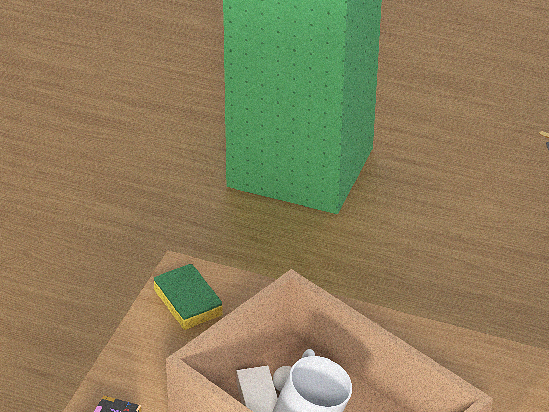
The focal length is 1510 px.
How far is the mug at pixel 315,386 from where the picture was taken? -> 2.18 metres
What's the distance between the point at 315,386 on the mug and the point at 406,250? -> 1.43 metres
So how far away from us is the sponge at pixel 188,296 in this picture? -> 2.36 metres
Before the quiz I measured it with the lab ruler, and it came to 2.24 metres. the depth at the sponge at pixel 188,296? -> 2.24 metres
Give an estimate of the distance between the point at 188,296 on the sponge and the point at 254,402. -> 0.24 metres
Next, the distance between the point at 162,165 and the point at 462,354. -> 1.55 metres
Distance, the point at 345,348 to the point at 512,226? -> 1.4 metres
